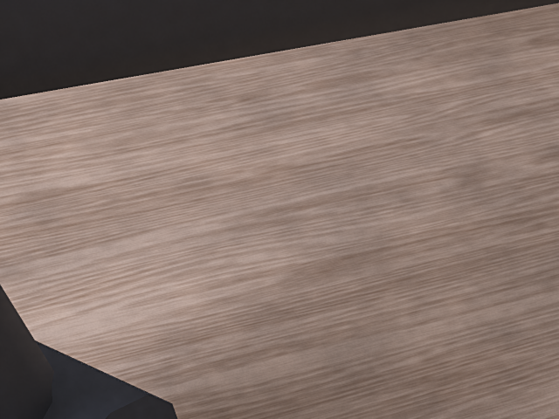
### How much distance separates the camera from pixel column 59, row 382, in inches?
15.7 inches

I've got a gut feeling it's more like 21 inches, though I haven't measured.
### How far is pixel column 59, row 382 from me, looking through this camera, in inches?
15.7 inches

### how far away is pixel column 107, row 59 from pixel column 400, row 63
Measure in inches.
22.5 inches

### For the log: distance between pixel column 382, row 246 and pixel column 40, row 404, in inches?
13 inches

